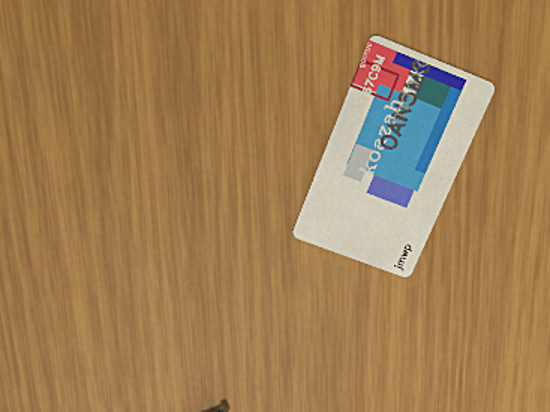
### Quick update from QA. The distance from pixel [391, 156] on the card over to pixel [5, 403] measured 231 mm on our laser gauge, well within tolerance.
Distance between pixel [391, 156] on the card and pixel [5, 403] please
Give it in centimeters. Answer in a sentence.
It's 23.1 cm.

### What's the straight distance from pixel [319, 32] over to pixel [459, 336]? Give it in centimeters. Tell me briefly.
Straight line: 16.4 cm.

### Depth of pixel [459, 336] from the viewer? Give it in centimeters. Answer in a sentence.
The depth is 35.2 cm.

